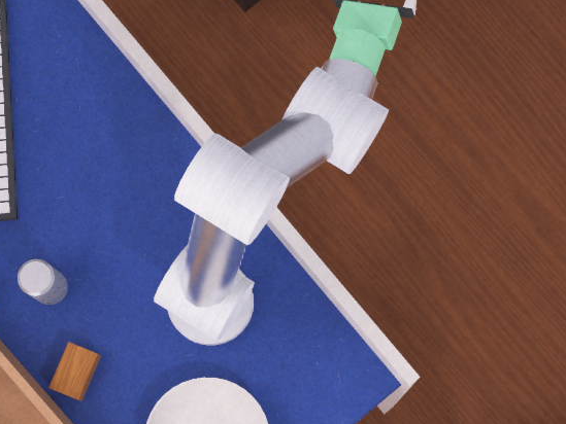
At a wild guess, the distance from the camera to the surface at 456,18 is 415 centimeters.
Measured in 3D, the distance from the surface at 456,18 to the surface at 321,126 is 151 centimeters.
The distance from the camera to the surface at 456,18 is 357 centimeters.
